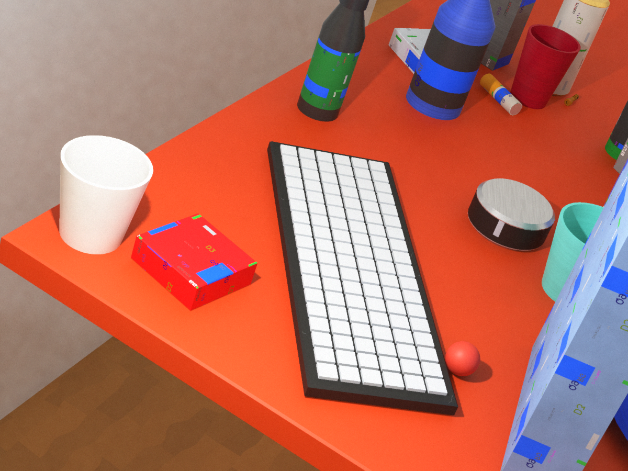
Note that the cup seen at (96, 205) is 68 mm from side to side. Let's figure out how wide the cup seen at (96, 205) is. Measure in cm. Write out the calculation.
True span ~ 6.8 cm (your figure)
So the width is 6.8 cm.
